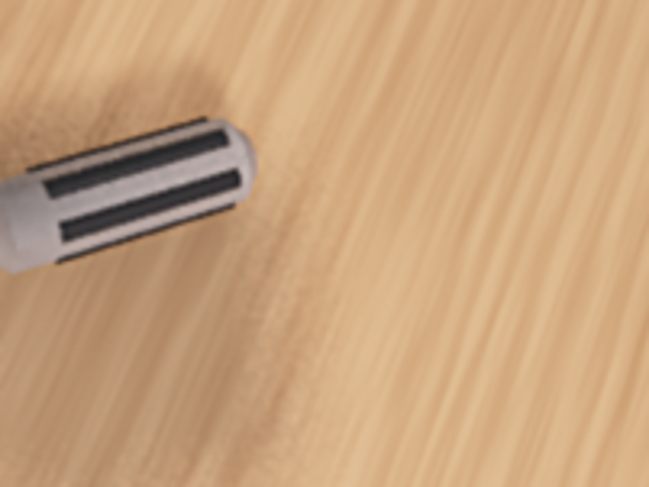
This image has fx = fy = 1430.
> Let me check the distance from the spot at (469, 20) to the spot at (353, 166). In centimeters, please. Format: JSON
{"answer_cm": 3.8}
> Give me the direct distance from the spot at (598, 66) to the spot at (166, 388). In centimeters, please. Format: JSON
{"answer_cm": 10.7}
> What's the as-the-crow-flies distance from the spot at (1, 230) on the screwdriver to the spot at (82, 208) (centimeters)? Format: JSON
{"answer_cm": 1.3}
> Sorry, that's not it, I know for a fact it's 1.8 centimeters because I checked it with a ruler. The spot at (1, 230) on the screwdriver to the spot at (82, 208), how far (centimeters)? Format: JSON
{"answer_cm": 1.8}
